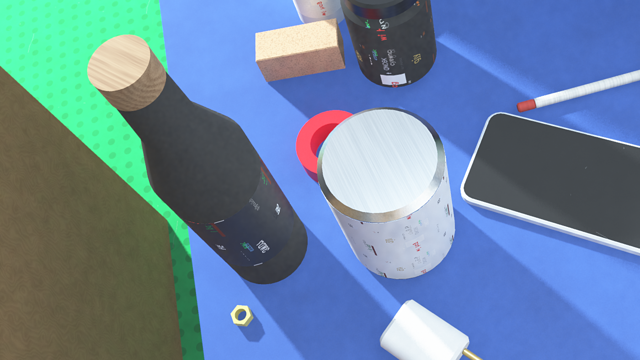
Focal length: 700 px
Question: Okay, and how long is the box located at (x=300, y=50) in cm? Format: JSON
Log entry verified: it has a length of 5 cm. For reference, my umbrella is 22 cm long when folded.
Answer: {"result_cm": 5}

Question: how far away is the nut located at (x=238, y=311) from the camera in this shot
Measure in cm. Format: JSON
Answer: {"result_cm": 35}

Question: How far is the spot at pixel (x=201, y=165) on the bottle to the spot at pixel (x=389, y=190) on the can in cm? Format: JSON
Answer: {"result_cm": 7}

